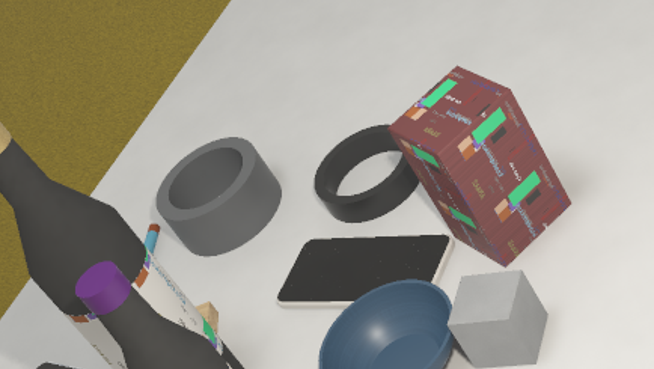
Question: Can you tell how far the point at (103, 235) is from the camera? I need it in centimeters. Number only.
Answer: 101.5

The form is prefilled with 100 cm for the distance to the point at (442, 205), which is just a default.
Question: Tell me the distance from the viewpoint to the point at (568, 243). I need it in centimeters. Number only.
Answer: 107

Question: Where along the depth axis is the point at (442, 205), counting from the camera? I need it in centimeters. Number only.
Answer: 109.9

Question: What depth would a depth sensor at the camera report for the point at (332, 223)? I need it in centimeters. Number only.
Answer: 122.8

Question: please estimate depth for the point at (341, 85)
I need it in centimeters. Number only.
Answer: 137.6

